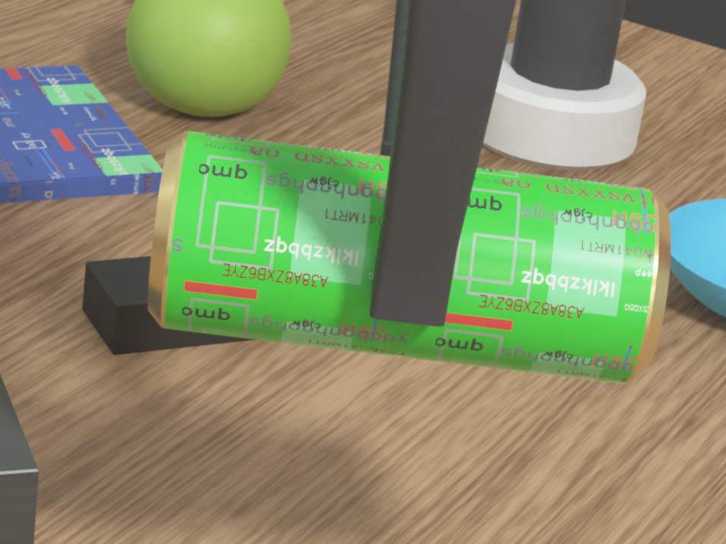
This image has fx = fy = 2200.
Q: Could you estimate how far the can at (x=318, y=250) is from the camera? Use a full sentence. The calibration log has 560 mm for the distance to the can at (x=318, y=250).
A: The depth of the can at (x=318, y=250) is 560 mm.
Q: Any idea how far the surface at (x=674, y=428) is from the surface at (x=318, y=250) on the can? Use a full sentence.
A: The straight-line distance between the surface at (x=318, y=250) on the can and the surface at (x=674, y=428) is 294 mm.
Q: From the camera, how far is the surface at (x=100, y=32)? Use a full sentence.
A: The depth of the surface at (x=100, y=32) is 1109 mm.
